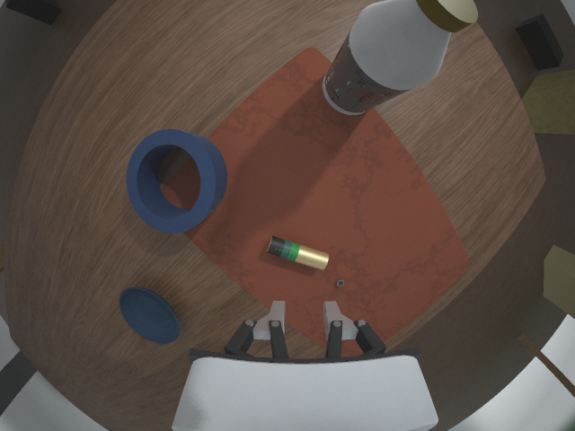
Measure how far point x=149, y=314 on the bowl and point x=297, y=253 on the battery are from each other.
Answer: 26.3 cm
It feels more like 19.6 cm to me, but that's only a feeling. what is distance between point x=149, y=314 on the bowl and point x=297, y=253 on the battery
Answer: 26.3 cm
